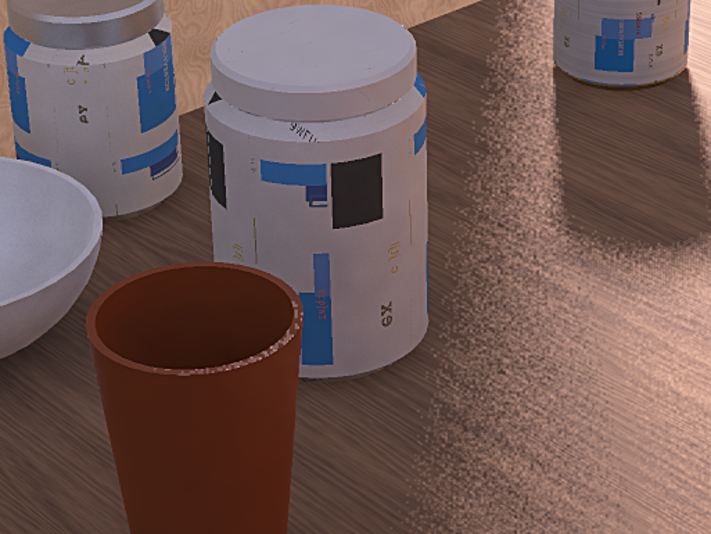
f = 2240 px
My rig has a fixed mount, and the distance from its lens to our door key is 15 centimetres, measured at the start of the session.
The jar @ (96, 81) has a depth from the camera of 94 centimetres.
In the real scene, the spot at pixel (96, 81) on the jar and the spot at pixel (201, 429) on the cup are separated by 29 centimetres, point to point.
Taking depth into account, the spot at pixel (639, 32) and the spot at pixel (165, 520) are 44 centimetres apart.
